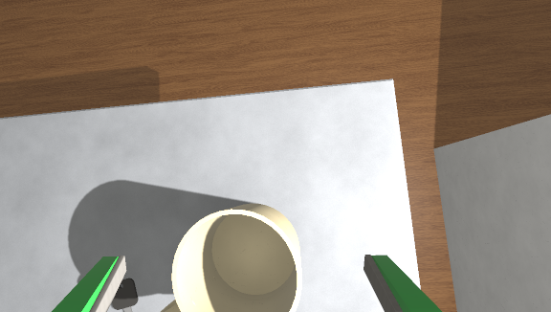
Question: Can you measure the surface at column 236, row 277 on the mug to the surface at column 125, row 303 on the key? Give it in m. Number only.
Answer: 0.107

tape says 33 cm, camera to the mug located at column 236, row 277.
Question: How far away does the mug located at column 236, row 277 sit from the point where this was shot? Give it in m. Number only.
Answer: 0.33

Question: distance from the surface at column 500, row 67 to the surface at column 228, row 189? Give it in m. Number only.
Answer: 1.246

